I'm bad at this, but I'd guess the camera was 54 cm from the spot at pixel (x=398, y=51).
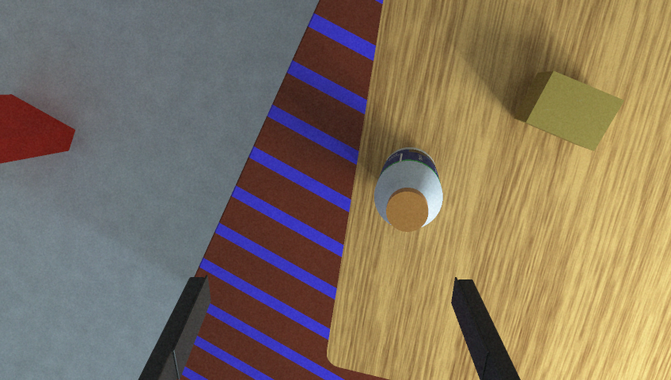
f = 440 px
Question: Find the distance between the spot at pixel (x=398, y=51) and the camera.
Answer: 42.4 cm

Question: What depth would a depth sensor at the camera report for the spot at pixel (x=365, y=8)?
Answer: 42.1 cm

